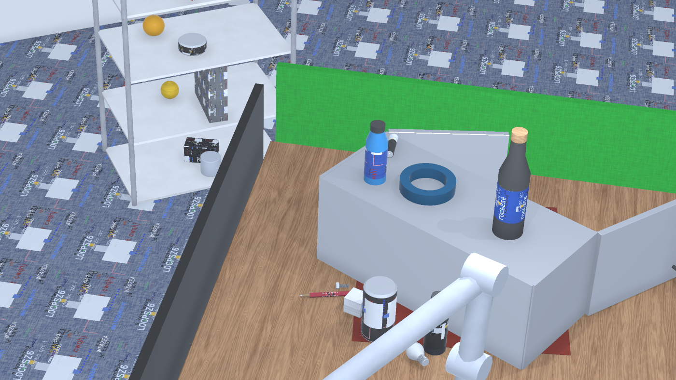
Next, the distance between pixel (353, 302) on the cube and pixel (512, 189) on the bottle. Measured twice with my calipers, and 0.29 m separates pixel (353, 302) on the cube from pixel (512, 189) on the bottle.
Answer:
0.29 m
